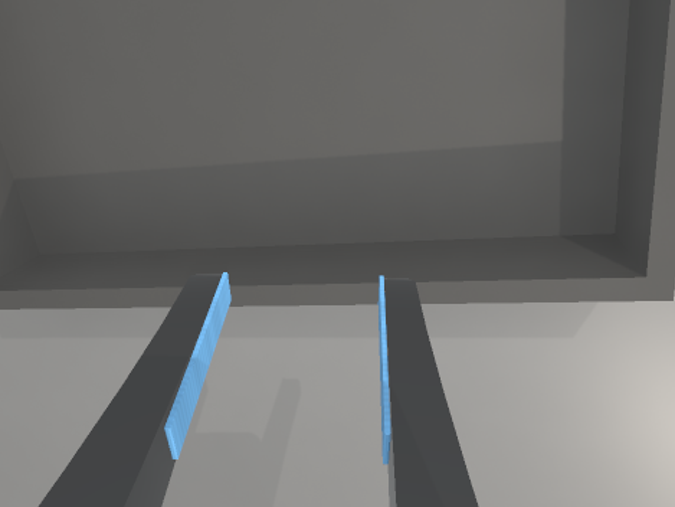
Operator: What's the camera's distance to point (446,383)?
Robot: About 21.4 cm
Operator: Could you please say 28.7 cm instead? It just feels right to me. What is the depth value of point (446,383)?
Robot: About 21.4 cm
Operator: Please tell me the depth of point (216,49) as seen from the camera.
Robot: About 17.6 cm
